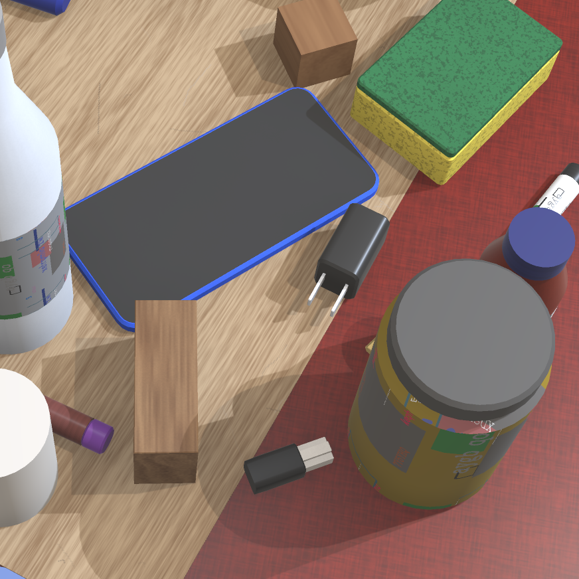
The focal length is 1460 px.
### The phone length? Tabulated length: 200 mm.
200 mm

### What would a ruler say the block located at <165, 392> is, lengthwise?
about 107 mm

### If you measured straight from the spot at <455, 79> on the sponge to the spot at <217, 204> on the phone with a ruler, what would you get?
about 178 mm

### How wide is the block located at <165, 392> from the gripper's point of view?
about 36 mm

